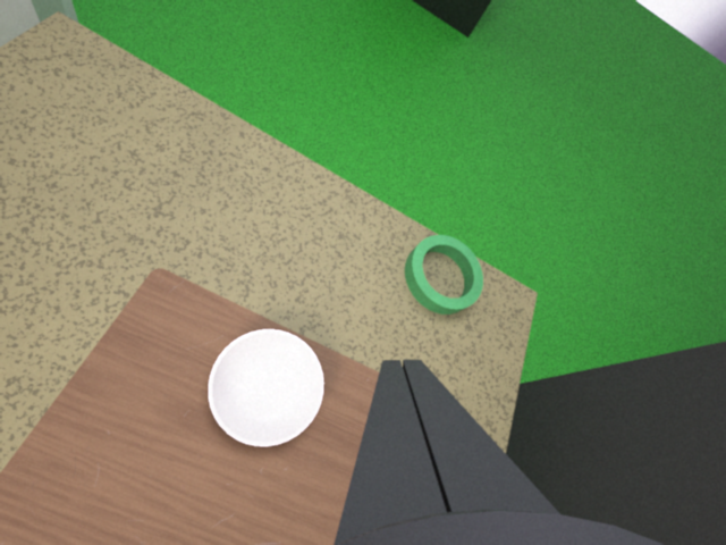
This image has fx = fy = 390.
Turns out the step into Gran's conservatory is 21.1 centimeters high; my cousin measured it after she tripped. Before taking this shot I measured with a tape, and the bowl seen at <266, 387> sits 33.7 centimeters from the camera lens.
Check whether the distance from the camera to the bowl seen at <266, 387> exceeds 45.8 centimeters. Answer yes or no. No
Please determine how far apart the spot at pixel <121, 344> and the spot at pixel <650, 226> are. 225.7 centimeters
